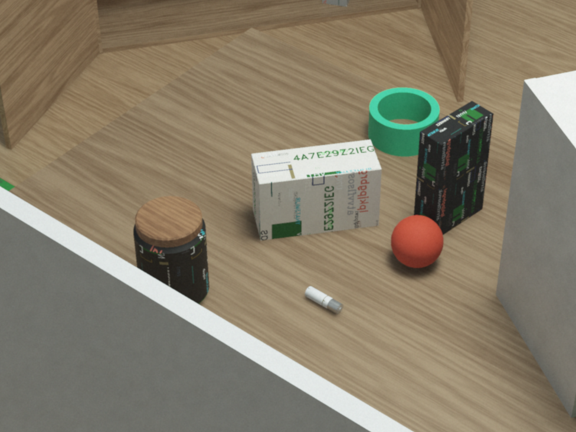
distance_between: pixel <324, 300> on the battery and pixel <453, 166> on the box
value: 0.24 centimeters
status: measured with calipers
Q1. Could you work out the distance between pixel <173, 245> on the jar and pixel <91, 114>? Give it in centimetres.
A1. 155.6 centimeters.

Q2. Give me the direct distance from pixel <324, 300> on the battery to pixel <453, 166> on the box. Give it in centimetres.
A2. About 23.6 centimeters, going by the photo. Is 0.24 centimeters a typo?

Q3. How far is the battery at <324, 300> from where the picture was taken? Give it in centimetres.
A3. 166.1 centimeters.

